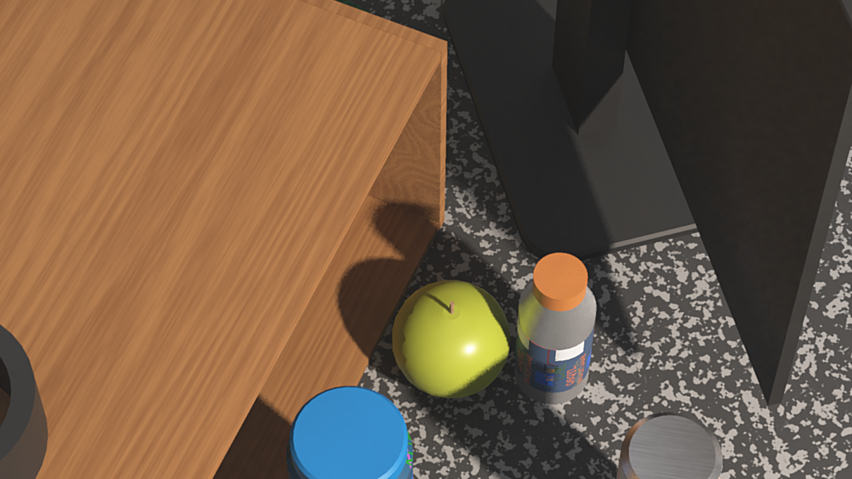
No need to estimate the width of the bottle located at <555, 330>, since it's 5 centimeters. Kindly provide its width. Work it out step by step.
Real span = 5.0 cm (as stated)
So the width is 5.0 cm.
